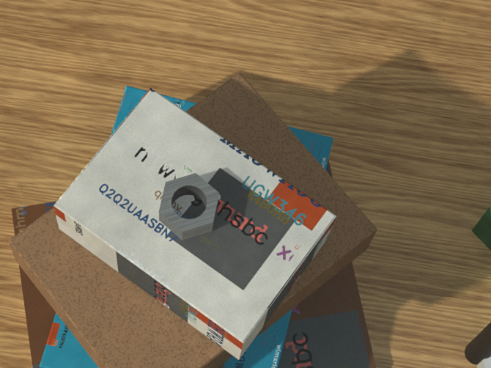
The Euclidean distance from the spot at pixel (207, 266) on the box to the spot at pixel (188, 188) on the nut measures 0.037 m.
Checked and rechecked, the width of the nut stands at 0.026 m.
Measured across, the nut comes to 0.026 m.
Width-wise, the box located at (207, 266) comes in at 0.115 m.
